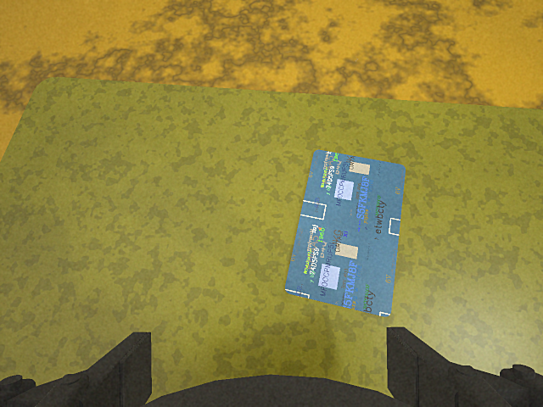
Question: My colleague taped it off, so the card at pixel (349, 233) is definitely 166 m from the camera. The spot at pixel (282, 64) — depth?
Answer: Roughly 211 mm from the viewpoint.

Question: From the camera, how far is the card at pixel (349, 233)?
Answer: Roughly 166 mm. The 166 m figure must have the wrong number or unit.

